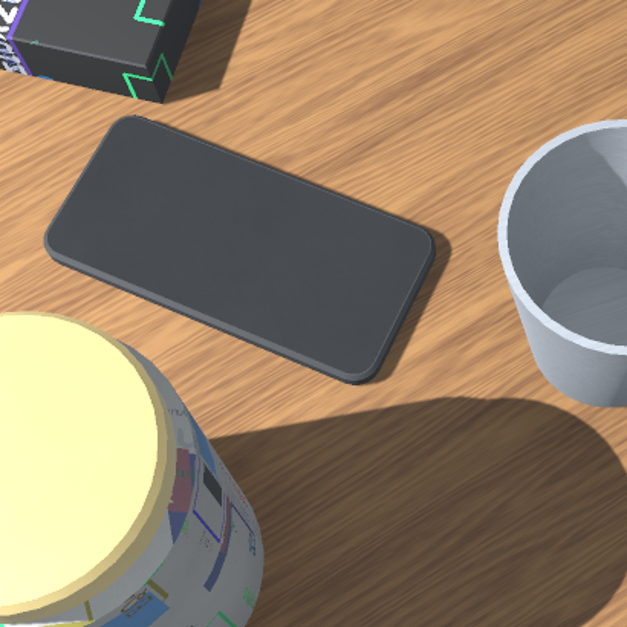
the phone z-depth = 51 centimetres.
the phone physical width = 7 centimetres.
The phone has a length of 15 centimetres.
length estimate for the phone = 15 centimetres.
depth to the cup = 52 centimetres.
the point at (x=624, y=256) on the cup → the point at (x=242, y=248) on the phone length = 15 centimetres.
